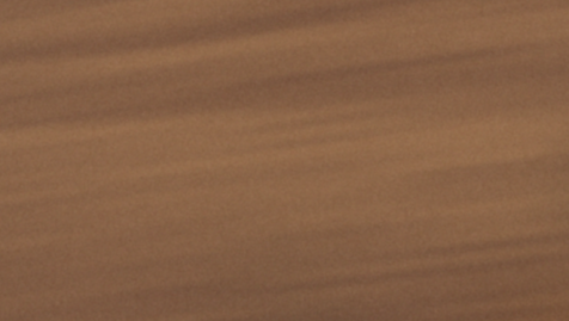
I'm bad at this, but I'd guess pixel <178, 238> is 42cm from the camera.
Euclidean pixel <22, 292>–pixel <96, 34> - 5.3cm
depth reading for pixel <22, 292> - 15.9cm
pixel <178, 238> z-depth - 16cm
